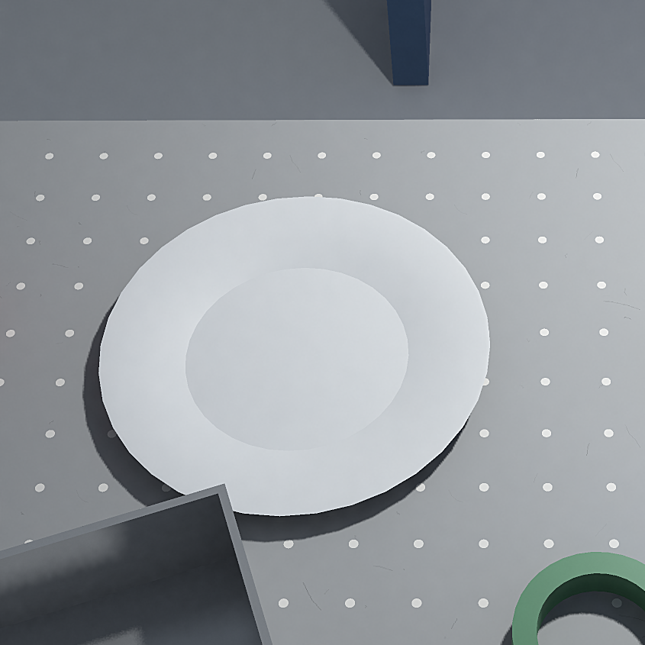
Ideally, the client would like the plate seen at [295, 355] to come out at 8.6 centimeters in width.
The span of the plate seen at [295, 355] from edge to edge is 26.3 centimeters.
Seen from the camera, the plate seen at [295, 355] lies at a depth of 109.7 centimeters.
